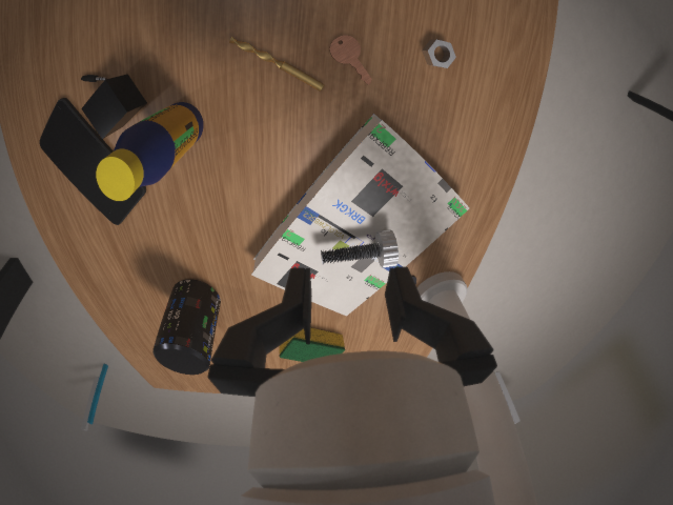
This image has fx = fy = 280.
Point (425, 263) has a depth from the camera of 378 millimetres.
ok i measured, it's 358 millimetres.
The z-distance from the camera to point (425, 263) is 358 millimetres.
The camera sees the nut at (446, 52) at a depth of 187 millimetres.
